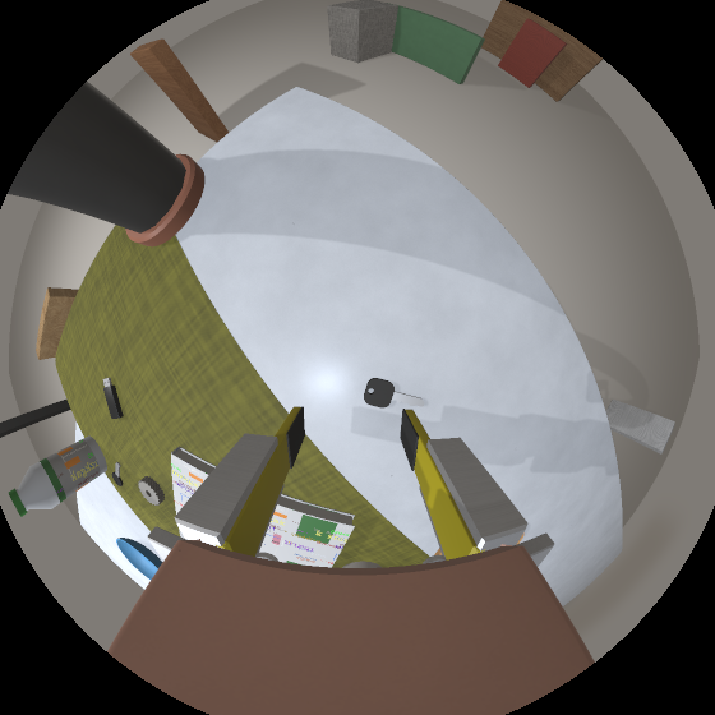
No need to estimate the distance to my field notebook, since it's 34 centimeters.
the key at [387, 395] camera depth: 16 centimeters
